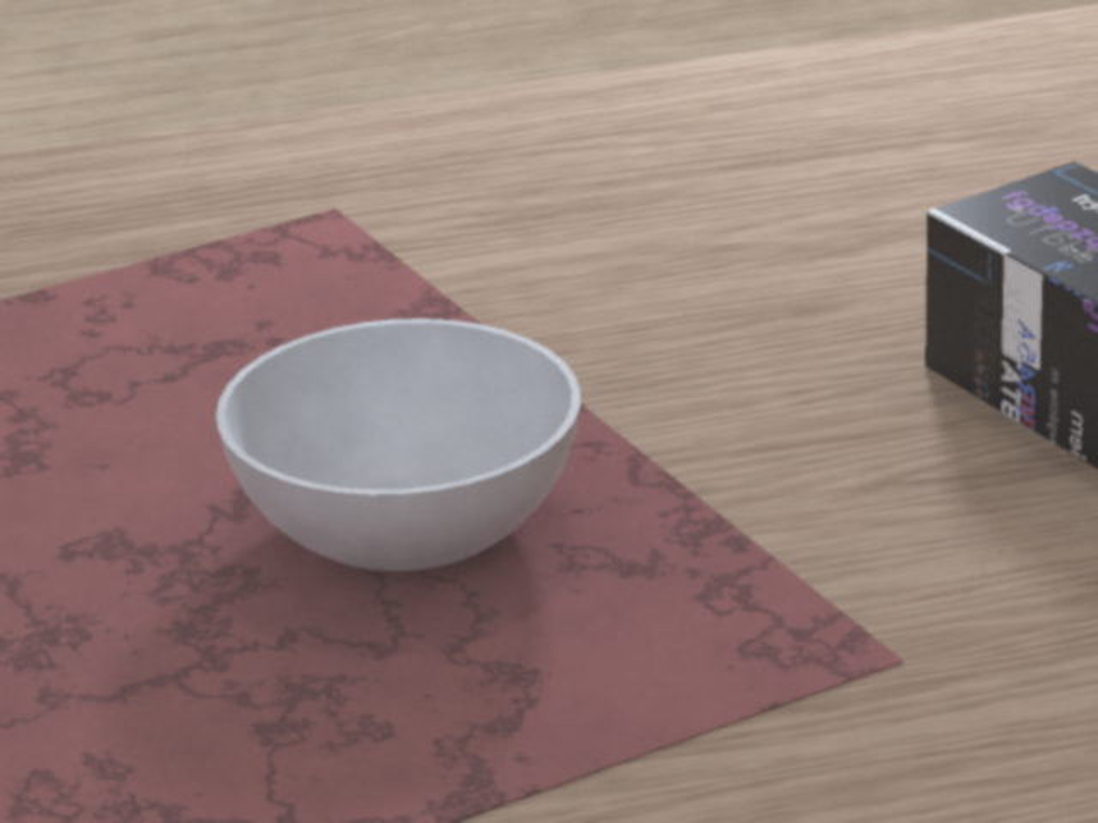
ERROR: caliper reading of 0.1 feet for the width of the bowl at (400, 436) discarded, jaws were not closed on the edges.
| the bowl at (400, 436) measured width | 0.4 feet |
